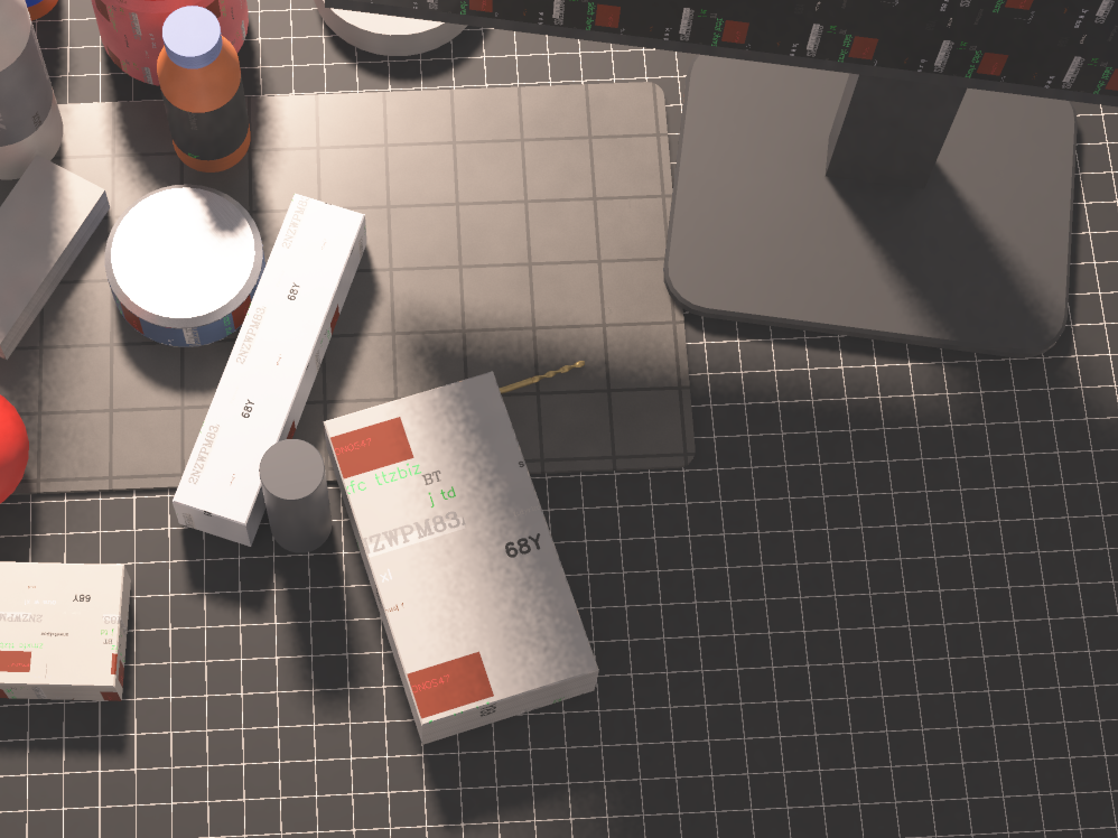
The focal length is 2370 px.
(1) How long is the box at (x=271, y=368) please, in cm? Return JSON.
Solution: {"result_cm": 19}
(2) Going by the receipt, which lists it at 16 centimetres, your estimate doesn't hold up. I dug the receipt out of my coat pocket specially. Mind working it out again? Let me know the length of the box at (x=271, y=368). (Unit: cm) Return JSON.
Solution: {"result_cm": 16}
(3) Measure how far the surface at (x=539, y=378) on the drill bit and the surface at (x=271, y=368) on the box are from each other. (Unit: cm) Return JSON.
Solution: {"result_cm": 12}
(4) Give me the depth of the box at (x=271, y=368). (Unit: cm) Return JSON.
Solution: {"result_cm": 105}
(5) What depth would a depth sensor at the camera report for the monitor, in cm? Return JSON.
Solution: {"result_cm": 111}
